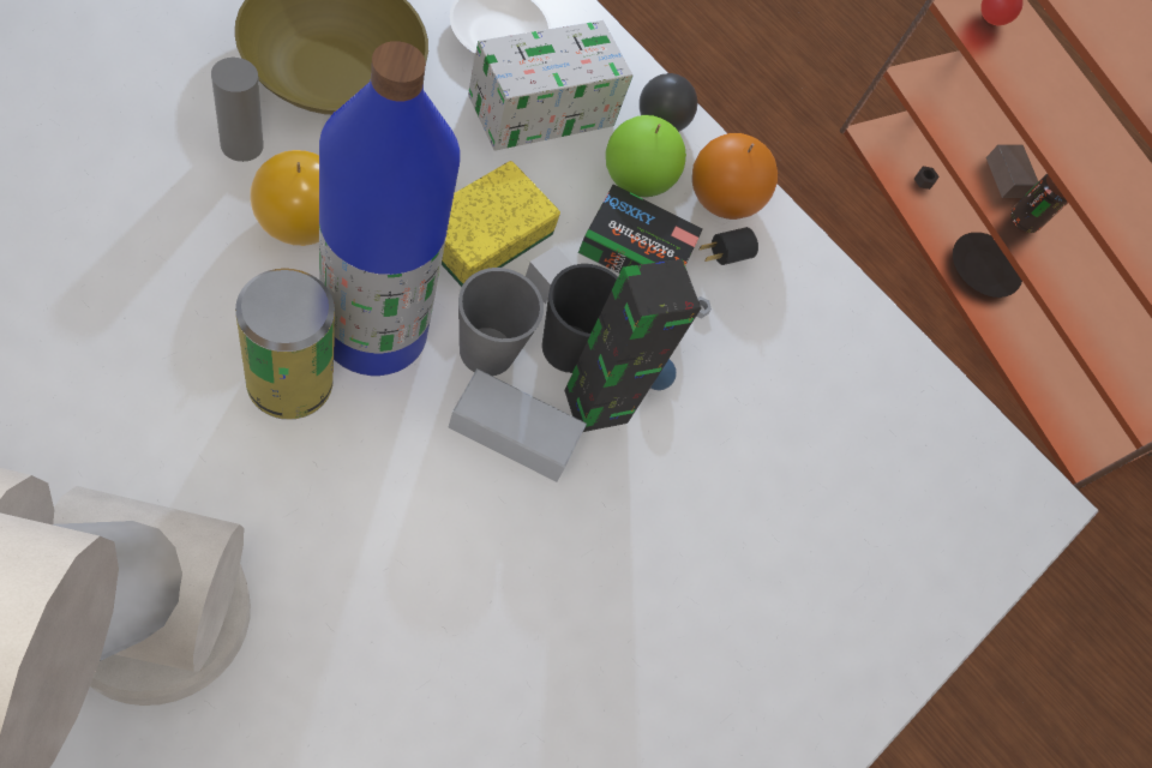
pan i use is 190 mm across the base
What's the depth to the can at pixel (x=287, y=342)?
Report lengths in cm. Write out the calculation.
True size ≈ 6.2 cm
Endpoints: (240, 344), (333, 344)
Size in pixels = 333 - 240 = 93 px
Focal length ≈ 1030 px
Distance = focal length * true size / size in pixels = 1030 * 6.2 / 93 = 68.7 cm
